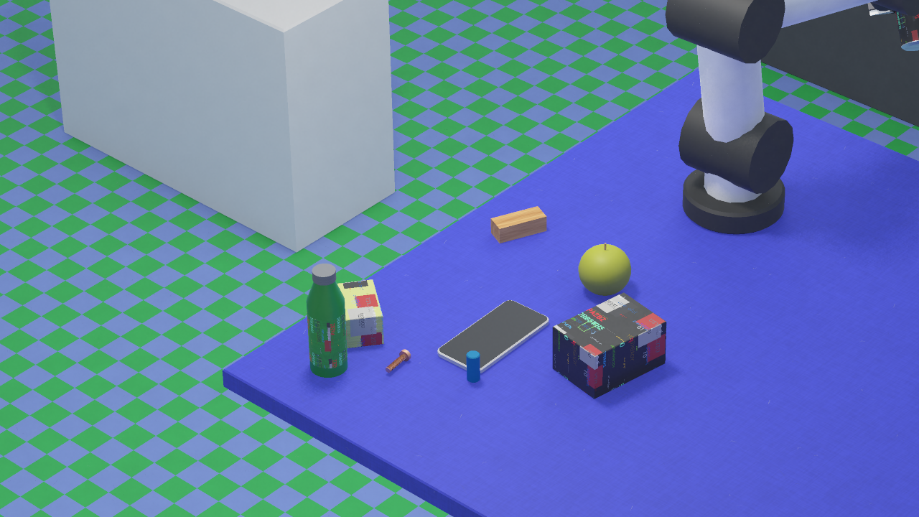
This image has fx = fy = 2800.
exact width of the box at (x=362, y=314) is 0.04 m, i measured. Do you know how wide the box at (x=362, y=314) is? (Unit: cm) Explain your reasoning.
True span = 4.0 cm (from the question)
So the width is 4.0 cm.
